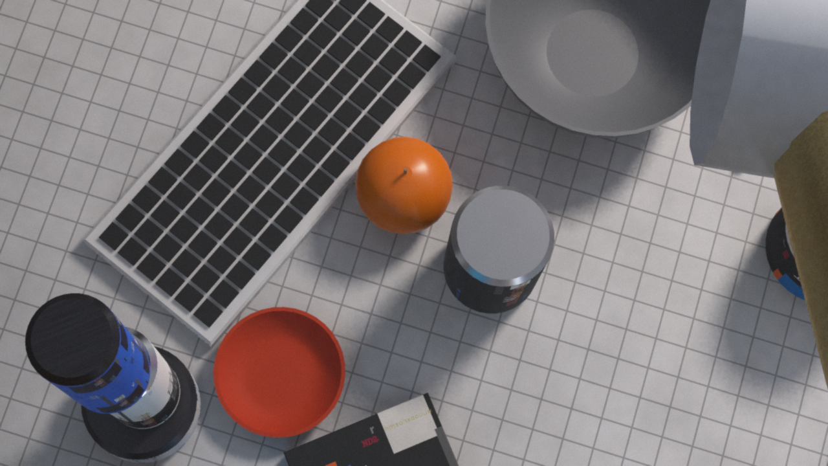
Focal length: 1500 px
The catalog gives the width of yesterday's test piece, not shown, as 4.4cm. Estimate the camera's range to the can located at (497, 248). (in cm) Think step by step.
Real size ≈ 7.1 cm
Edges: (452, 227), (541, 271)
Size in the image = √((541 - 452)² + (271 - 227)²) = 99 px
Depth = focal length · real size / size in the image = 1500 · 7.1 / 99 = 107.6 cm
